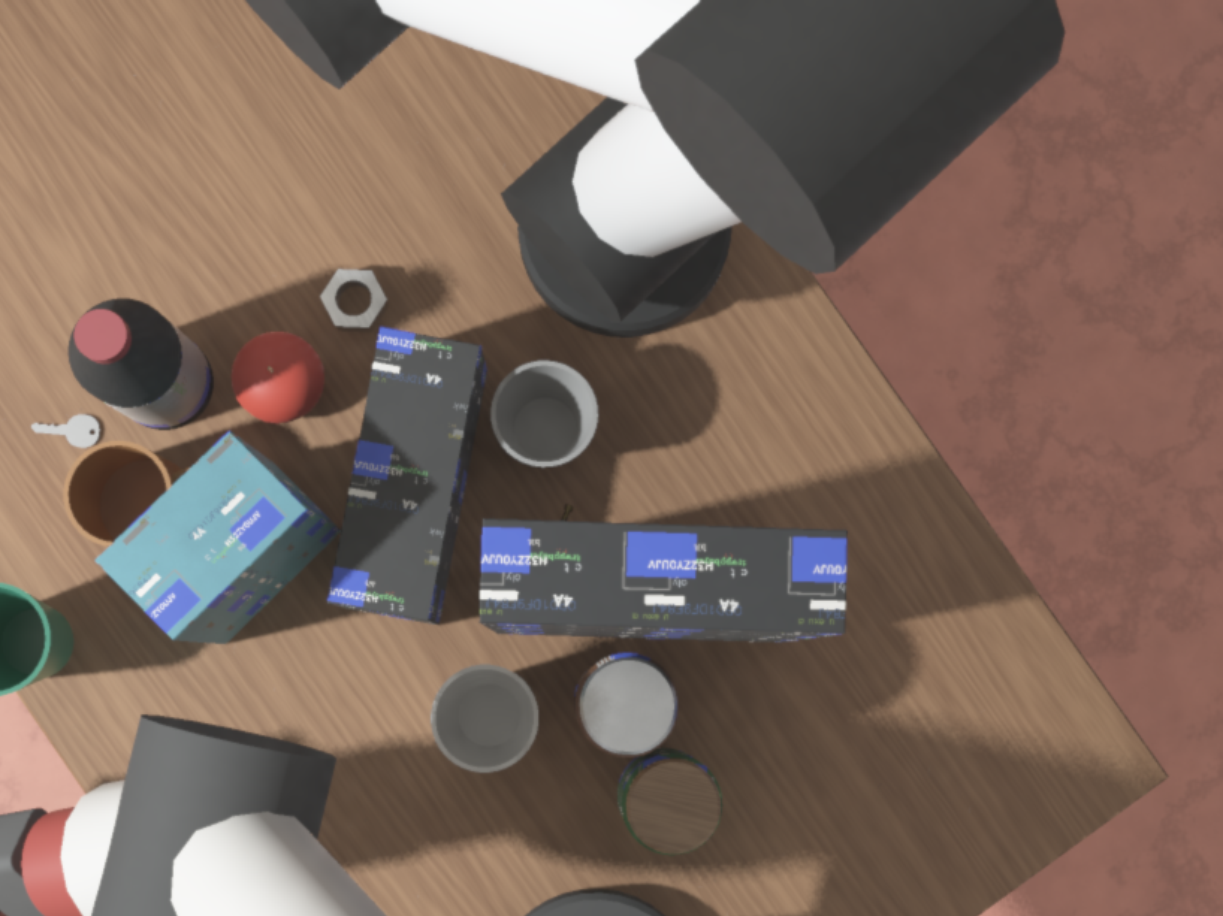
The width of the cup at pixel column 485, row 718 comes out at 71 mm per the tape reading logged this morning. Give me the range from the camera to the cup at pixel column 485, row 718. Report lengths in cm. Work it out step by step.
Physical size = 7.1 cm (given)
Opposite edges: (431, 718), (537, 718)
Size in the image = 537 - 431 = 106 px
Focal length: about 1890 px
Depth = focal length * physical size / size in the image = 1890 * 7.1 / 106 = 126.6 cm
